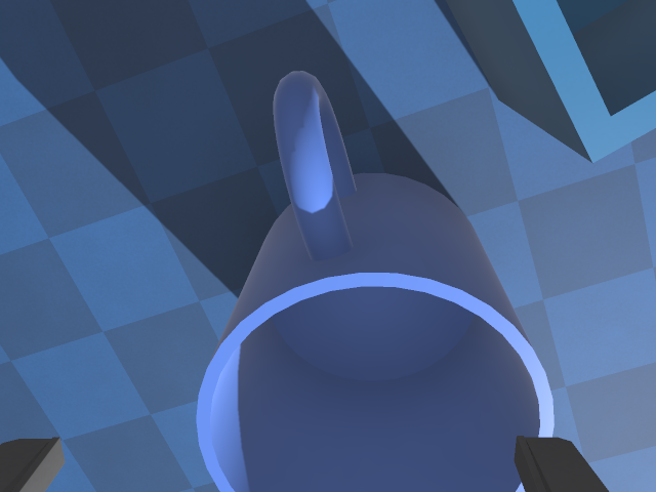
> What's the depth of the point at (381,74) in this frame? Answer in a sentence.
It's about 17.4 cm away.
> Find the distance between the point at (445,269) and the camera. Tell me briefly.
12.2 cm or so.
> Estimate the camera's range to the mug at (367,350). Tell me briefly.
20.4 cm or so.
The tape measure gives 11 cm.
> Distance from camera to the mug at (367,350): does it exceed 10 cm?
Yes.
